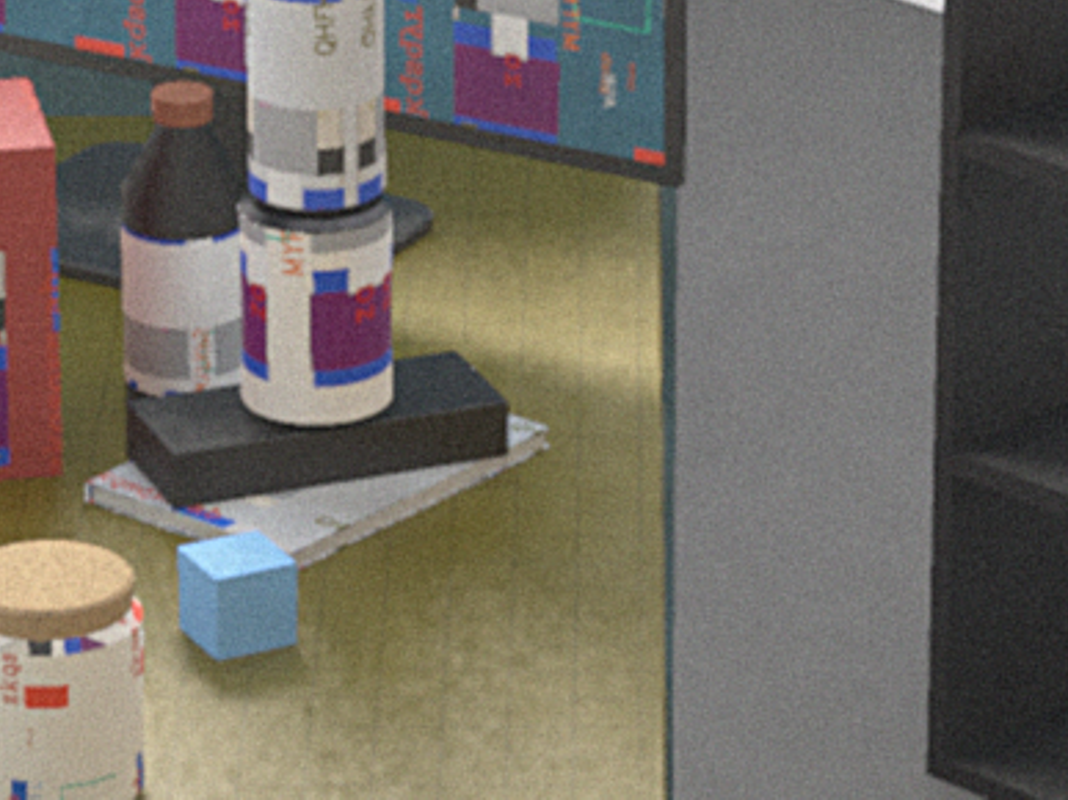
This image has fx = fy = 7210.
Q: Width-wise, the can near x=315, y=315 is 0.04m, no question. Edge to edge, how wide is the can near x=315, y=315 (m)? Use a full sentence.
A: The width of the can near x=315, y=315 is 0.04m.
